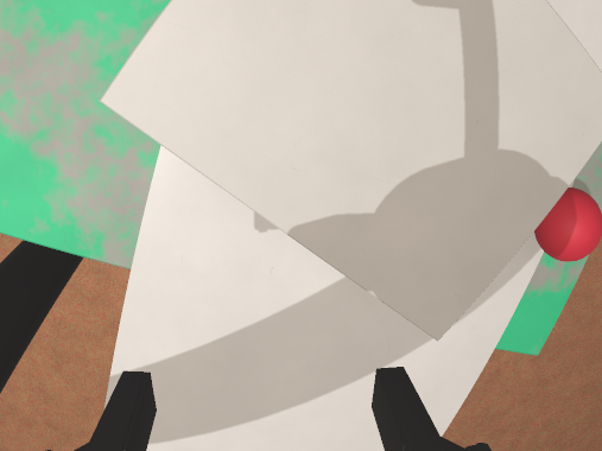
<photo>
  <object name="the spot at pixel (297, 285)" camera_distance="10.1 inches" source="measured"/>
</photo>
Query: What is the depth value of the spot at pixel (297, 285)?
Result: 10.1 inches
